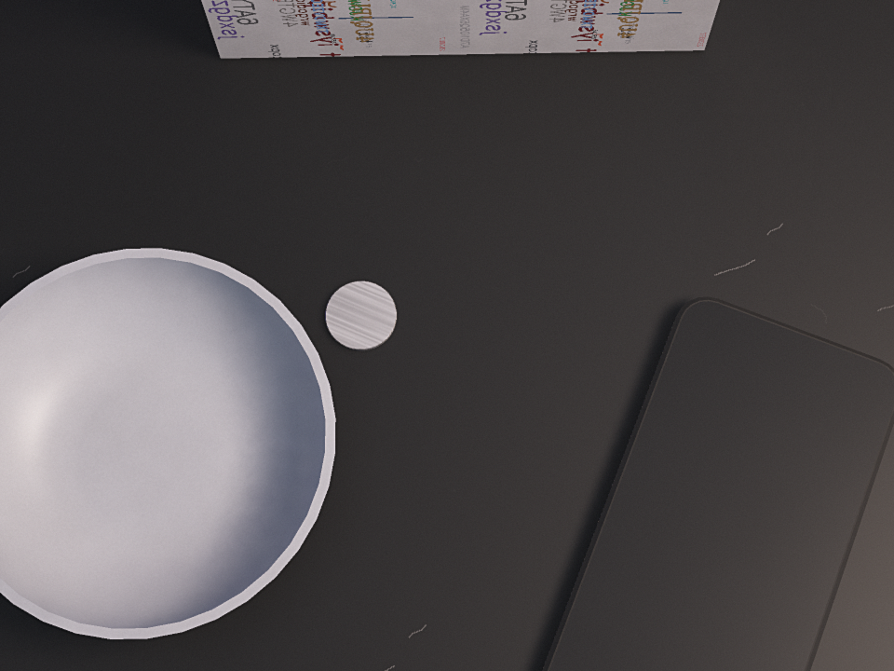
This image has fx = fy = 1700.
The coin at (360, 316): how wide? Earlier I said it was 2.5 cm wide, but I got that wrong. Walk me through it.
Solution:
Depth ~ 54.1 cm
Opposite edges: (325, 315), (396, 315)
Apparent size = 396 - 325 = 71 px
True size = depth * apparent size / focal length = 54.1 * 71 / 1700 = 2.3 cm
